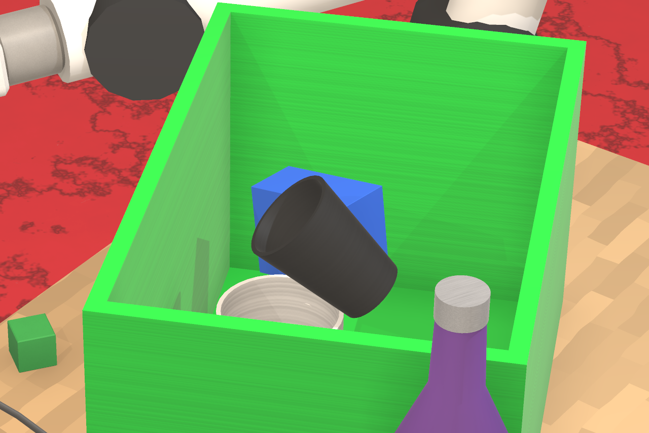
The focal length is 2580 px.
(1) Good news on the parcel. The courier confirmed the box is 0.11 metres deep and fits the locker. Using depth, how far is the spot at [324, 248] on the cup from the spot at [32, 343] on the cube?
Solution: 0.28 metres
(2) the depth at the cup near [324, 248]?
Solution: 1.63 metres
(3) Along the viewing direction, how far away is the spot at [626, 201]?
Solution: 2.01 metres
